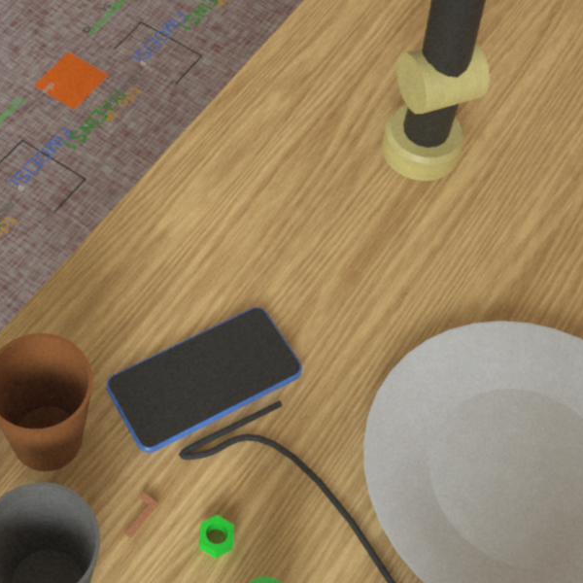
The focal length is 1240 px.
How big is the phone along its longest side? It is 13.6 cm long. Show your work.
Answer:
Physical size ~ 13.6 cm (given)
Answer: 13.6 cm
